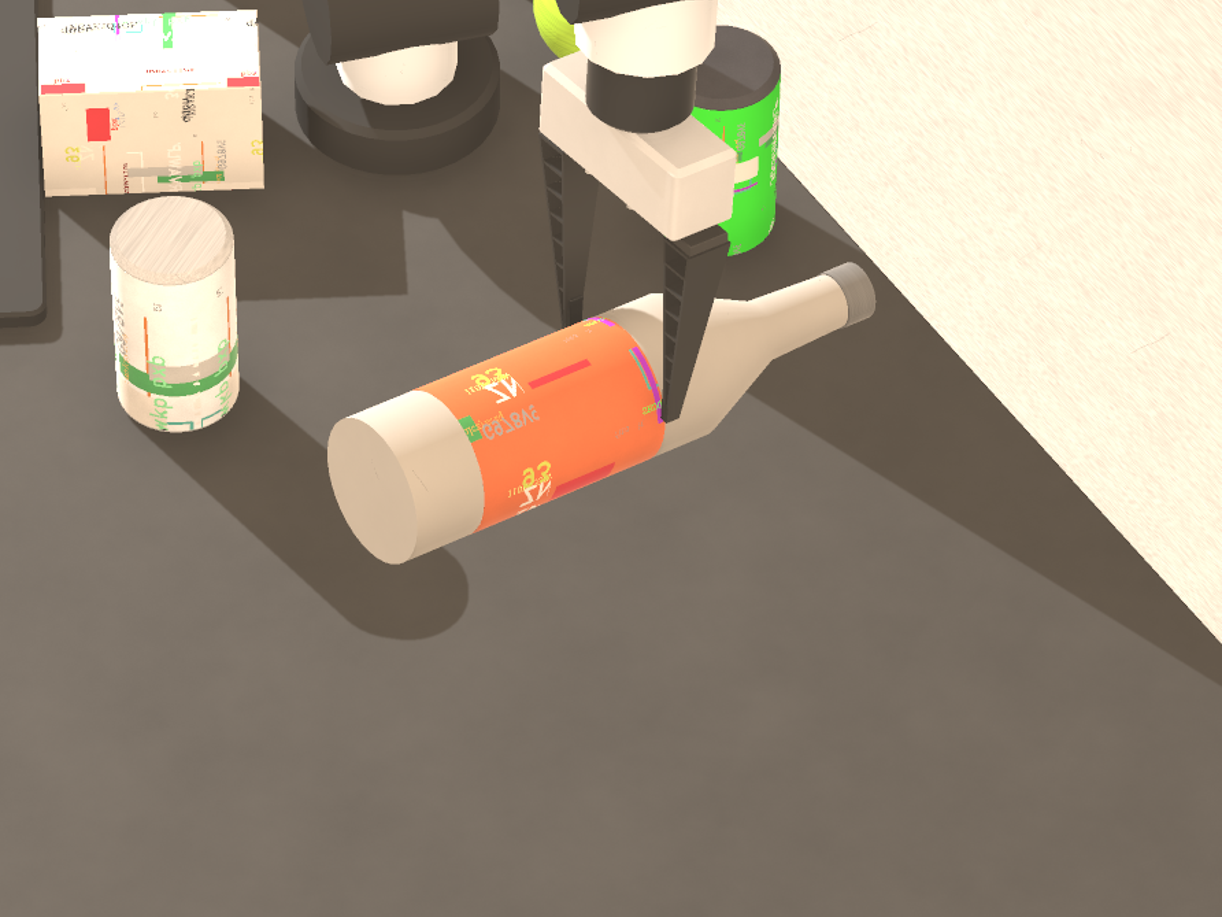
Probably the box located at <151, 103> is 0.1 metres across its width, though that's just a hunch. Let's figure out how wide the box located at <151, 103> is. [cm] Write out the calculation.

Distance: about 392.0 cm
Edge pixels: (40, 107), (261, 99)
Apparent span = sqrt((261 - 40)^2 + (107 - 99)^2) = 221 px
Focal length: about 7120 px
Real span = distance * apparent span / focal length = 392.0 * 221 / 7120 = 12.2 cm
